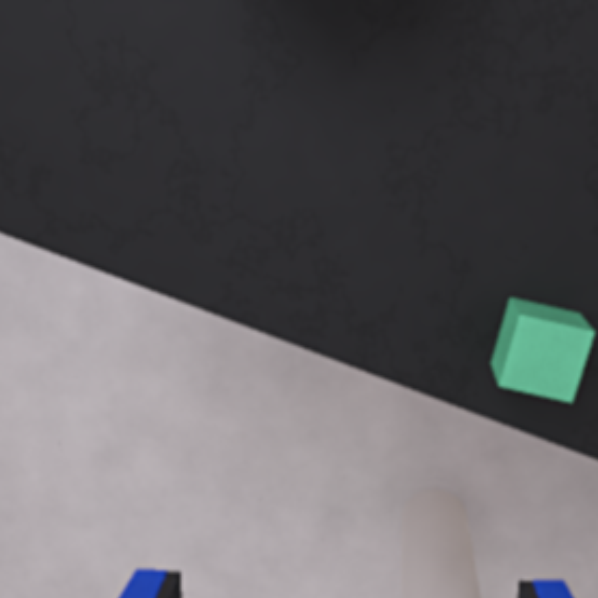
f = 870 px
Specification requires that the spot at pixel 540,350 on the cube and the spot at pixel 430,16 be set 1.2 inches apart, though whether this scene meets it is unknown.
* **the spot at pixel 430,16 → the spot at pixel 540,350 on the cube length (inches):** 6.2
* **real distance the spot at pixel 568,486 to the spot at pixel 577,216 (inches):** 31.9
